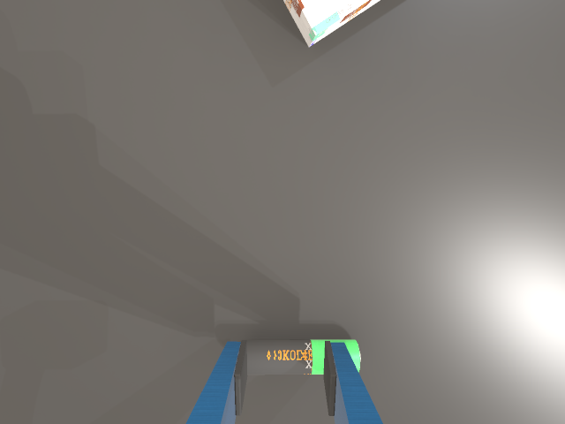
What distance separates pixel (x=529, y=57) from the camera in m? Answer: 0.13 metres
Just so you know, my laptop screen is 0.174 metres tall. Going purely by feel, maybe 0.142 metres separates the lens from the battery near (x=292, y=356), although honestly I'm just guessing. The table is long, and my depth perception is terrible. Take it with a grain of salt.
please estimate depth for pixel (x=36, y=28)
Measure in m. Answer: 0.124 metres
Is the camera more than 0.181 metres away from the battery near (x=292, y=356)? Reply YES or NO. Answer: NO
